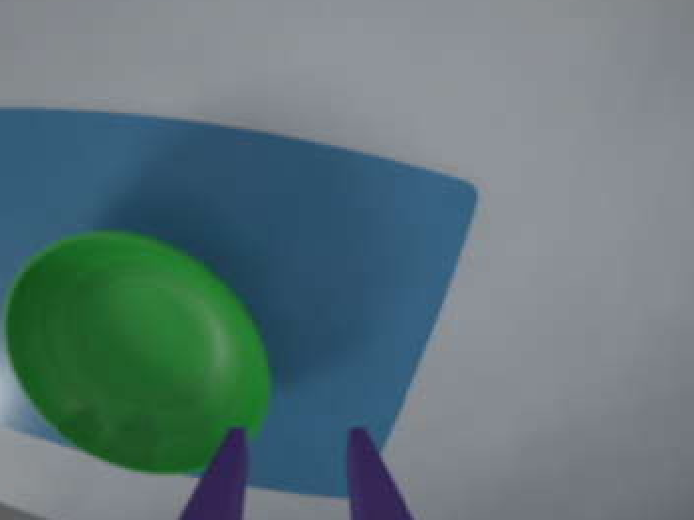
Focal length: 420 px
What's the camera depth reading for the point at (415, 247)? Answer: about 224 mm
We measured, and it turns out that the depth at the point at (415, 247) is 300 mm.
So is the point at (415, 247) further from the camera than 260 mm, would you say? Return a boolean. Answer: true
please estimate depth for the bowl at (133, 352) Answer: about 300 mm
